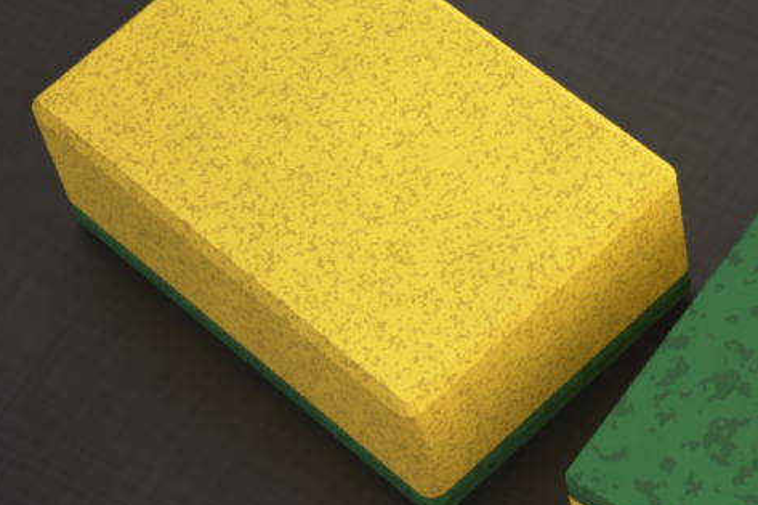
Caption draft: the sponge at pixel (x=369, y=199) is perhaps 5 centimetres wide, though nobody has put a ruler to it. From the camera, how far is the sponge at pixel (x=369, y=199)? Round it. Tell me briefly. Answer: Somewhere near 61 centimetres.
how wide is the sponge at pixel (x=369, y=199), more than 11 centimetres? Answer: no
